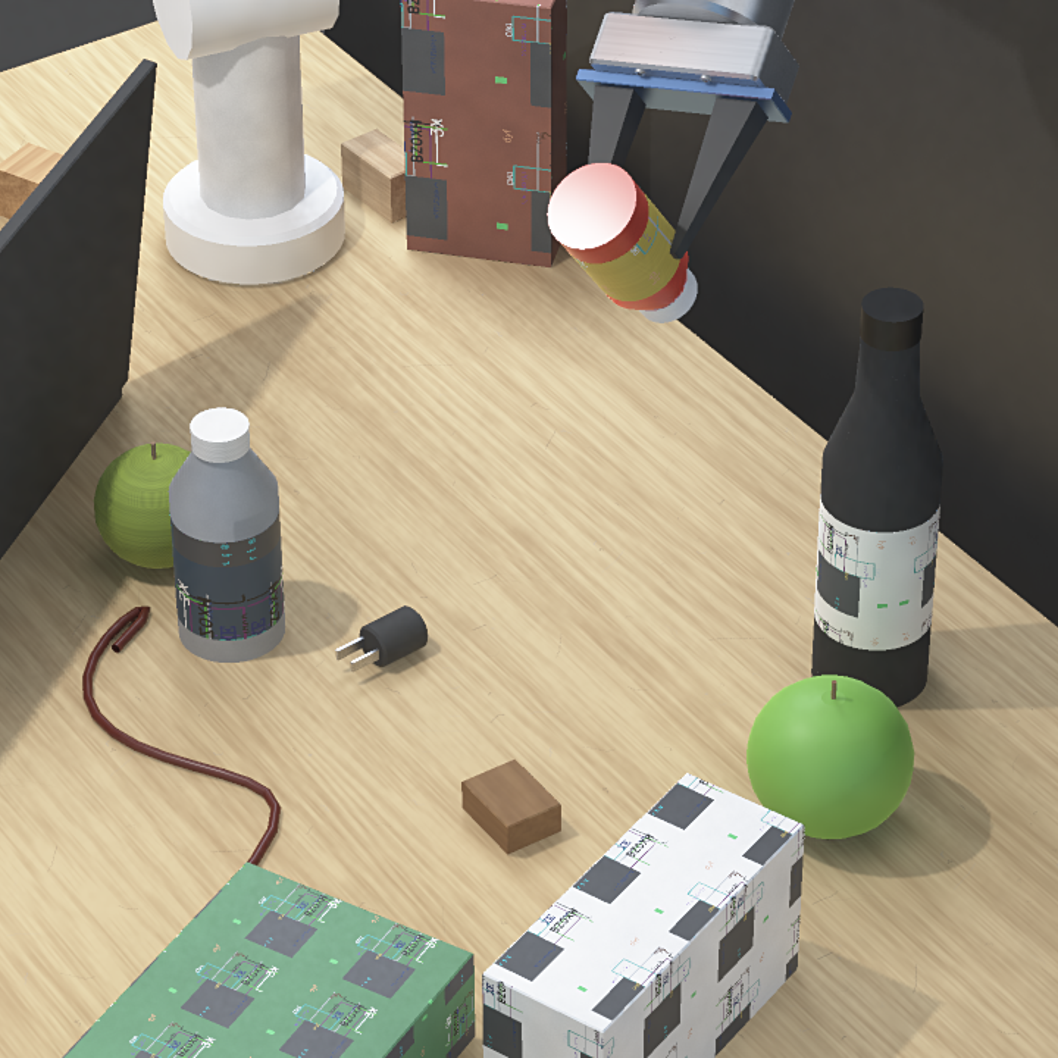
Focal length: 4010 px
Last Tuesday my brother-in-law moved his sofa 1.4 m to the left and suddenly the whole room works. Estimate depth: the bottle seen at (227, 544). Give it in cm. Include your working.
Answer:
True size ≈ 5.5 cm
Opposite edges: (173, 538), (280, 532)
Size in pixels = sqrt((280 - 173)^2 + (538 - 532)^2) = 107 px
Distance from the camera = focal length * true size / size in pixels = 4010 * 5.5 / 107 = 206.1 cm
